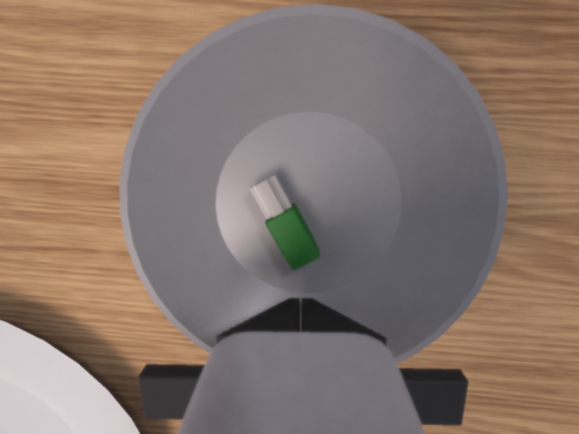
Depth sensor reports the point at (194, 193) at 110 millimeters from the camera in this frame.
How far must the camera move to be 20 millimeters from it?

90 millimeters

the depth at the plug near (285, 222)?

104 millimeters

